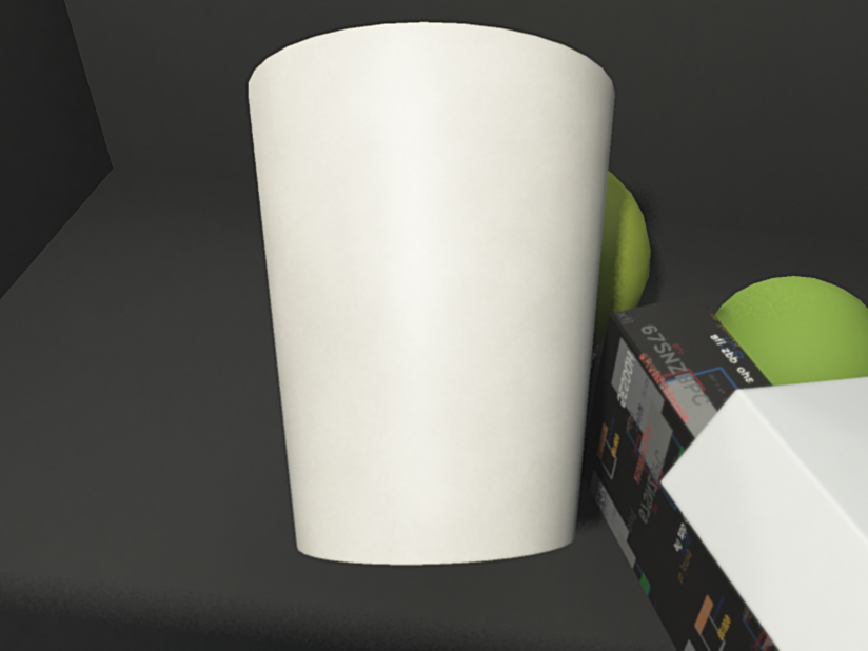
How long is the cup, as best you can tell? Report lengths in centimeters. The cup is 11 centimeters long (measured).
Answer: 11 centimeters.
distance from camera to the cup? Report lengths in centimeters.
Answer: Roughly 16.7 centimeters.
